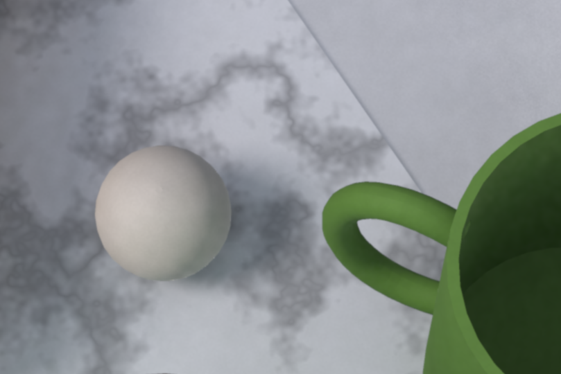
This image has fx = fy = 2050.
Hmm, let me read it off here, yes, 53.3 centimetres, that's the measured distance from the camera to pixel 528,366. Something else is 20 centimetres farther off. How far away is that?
73.3 centimetres
